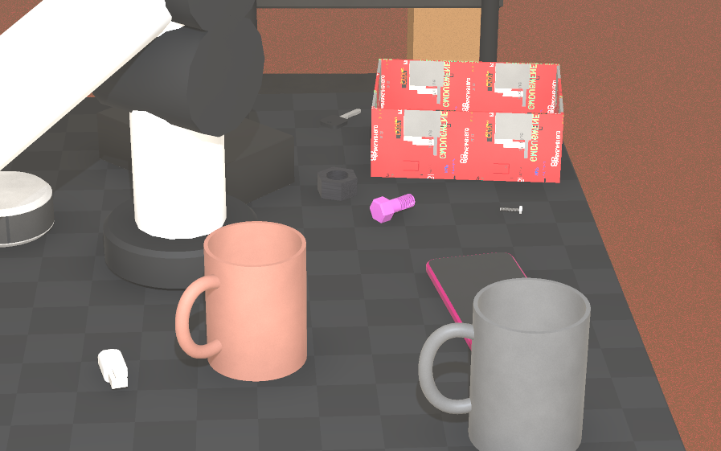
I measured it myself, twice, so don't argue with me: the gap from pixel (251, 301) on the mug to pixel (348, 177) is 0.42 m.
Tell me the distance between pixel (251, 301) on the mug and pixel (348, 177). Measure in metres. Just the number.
0.42
